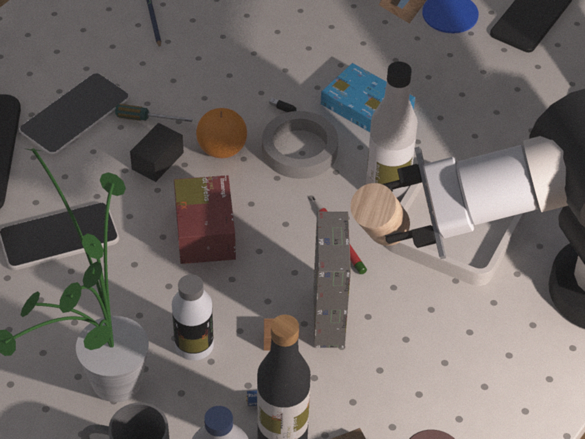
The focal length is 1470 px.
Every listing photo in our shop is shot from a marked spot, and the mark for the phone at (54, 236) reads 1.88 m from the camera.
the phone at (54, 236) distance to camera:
1.88 m
